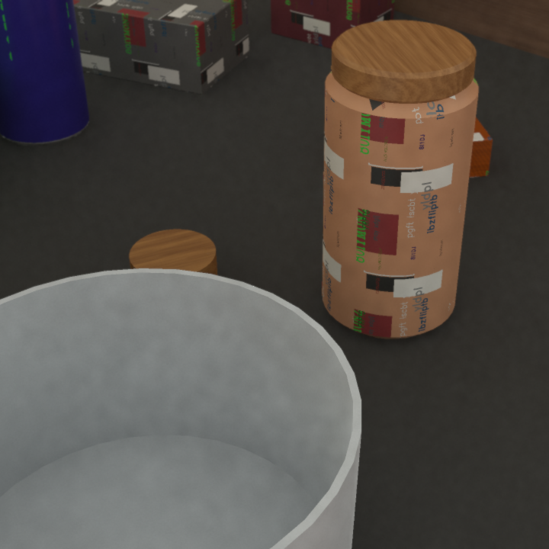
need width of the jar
7.1 centimetres
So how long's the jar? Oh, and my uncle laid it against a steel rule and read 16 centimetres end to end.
16 centimetres
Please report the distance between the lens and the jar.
45.8 centimetres
